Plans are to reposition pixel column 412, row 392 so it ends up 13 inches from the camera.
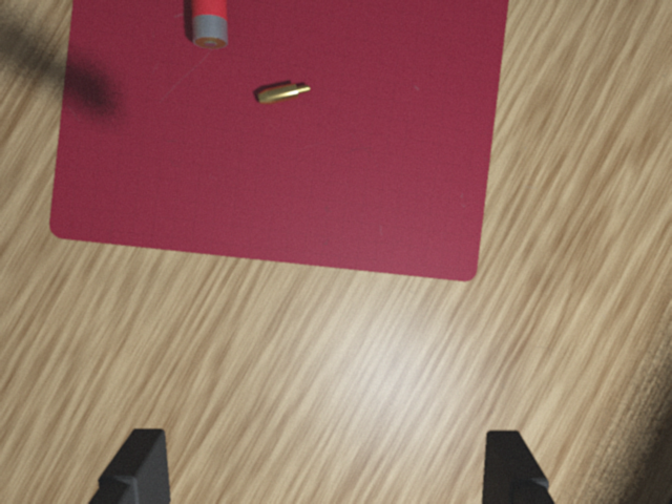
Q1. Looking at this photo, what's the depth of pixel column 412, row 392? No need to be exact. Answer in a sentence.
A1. It's roughly 18 inches from the lens.

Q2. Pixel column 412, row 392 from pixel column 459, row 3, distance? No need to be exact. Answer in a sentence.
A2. They're about 13 inches apart.

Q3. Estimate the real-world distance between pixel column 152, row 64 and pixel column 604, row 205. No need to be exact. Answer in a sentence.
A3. It's about 16 inches.

